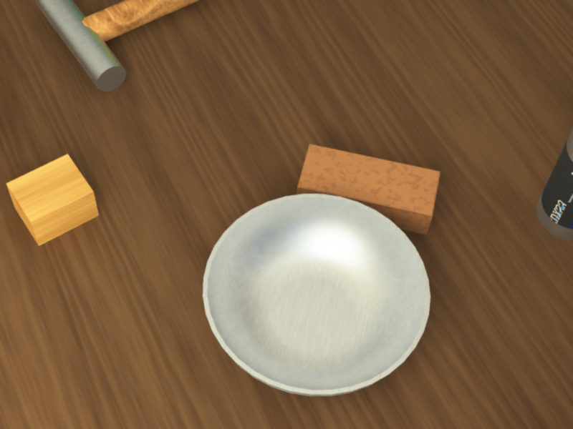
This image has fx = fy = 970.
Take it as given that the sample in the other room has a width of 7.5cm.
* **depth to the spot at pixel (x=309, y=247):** 71.3cm
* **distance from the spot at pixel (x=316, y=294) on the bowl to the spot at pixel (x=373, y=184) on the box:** 9.4cm
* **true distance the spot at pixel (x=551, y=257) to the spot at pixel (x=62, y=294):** 36.1cm
